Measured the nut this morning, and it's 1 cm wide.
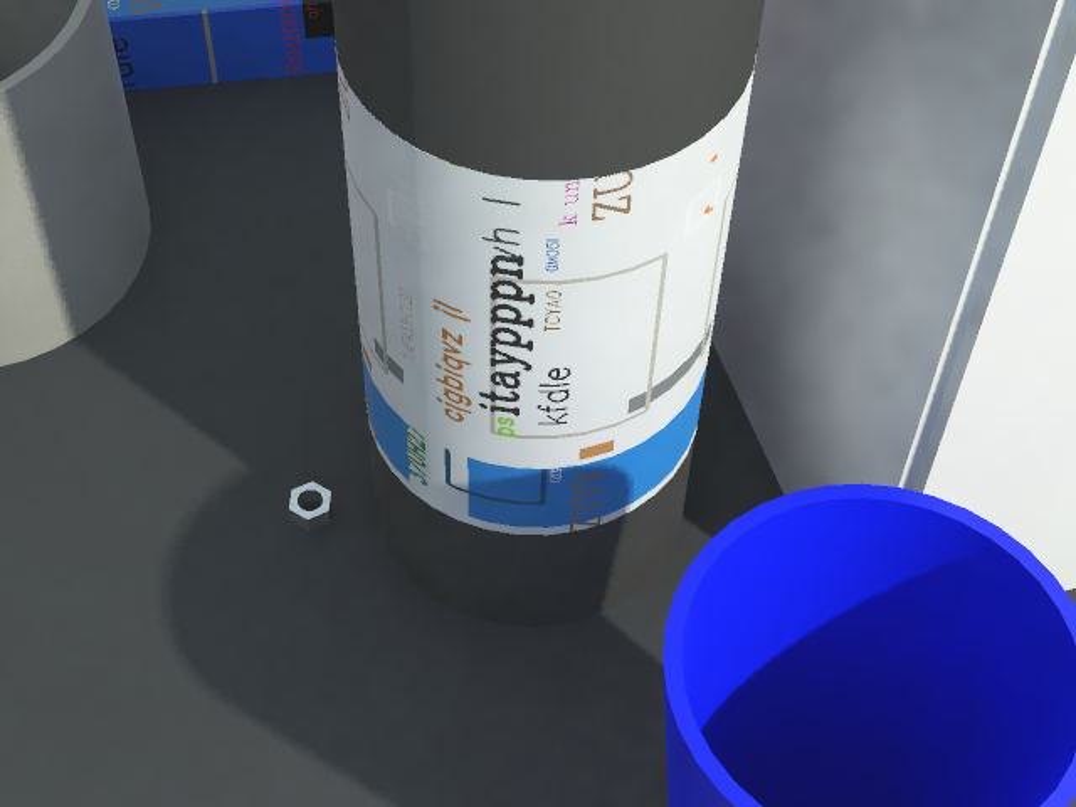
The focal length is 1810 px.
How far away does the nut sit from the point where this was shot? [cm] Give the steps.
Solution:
Physical size = 1.0 cm (given)
Edges: (290, 505), (332, 505)
Apparent size = 332 - 290 = 42 px
Distance from the camera = focal length * physical size / apparent size = 1810 * 1.0 / 42 = 43.1 cm
